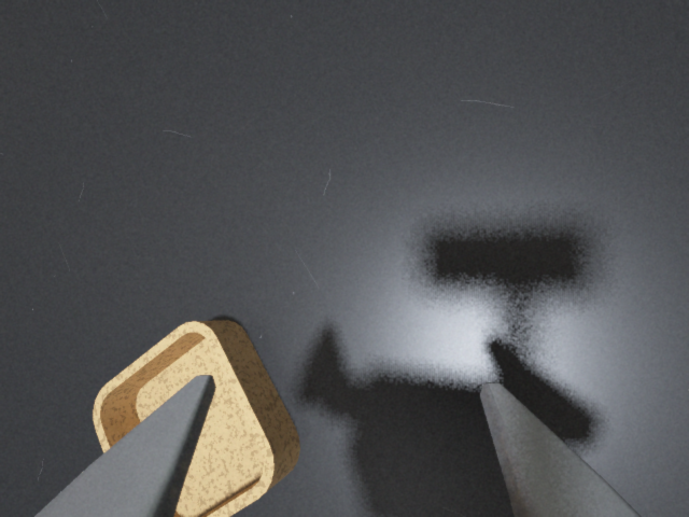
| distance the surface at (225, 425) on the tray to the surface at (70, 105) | 10.6 inches |
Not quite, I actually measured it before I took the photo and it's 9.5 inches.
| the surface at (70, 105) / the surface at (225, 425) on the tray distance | 9.5 inches |
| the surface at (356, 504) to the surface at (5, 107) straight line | 14.3 inches |
